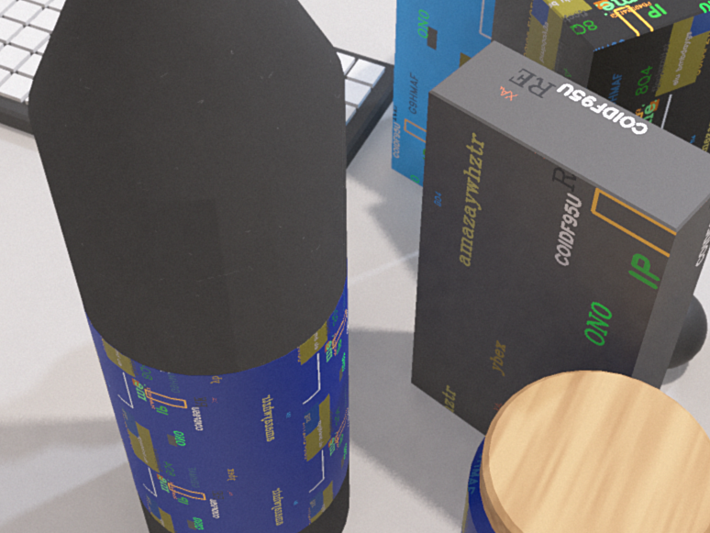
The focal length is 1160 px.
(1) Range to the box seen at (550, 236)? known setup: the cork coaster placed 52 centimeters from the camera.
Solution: The box seen at (550, 236) sits about 40.4 centimeters away.
